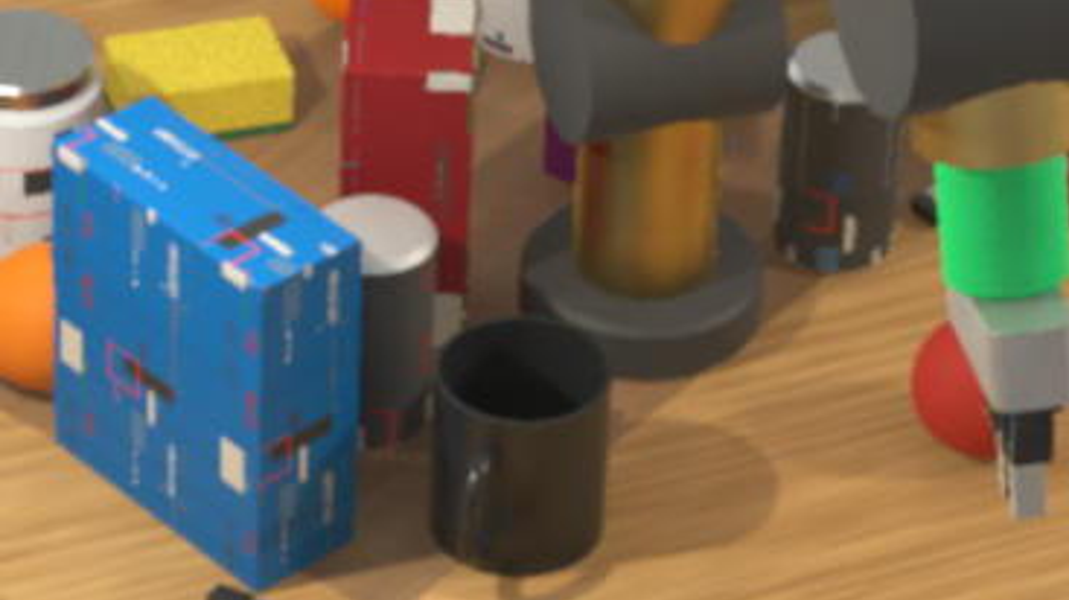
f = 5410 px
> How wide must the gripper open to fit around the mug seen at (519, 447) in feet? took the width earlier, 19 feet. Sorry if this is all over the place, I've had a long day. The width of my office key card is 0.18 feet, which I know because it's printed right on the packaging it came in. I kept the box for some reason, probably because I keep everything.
About 0.3 feet, going by the photo. Is 19 feet a typo?
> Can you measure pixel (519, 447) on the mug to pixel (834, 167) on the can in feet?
approximately 1 foot
